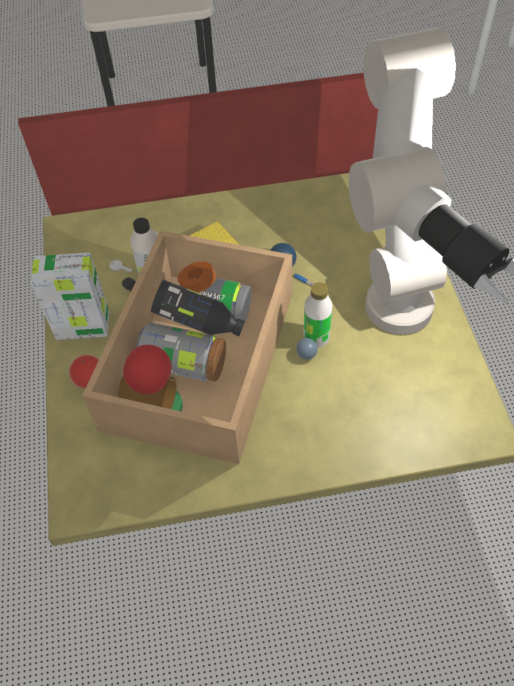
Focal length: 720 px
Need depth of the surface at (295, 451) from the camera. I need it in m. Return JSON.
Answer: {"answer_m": 1.24}
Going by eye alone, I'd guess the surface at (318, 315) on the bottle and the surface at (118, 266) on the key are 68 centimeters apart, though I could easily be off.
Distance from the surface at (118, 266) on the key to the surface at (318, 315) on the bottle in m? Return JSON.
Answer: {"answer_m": 0.46}
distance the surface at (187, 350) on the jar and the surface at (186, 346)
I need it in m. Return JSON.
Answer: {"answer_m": 0.01}
